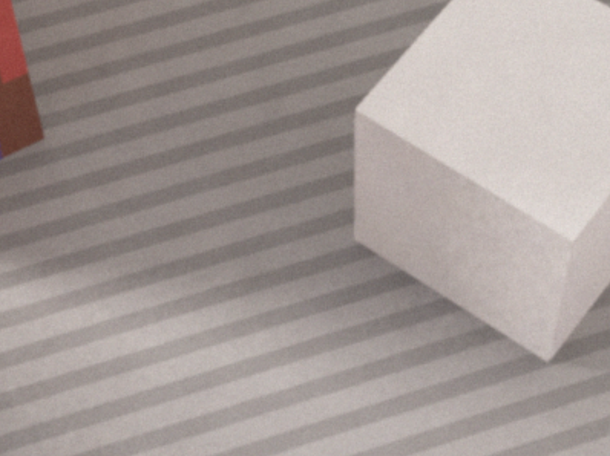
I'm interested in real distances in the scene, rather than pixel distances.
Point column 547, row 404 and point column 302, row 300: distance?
around 0.065 m
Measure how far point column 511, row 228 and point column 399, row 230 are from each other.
around 0.042 m
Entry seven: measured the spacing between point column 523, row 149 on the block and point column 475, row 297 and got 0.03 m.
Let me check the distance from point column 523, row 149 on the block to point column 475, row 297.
0.03 m
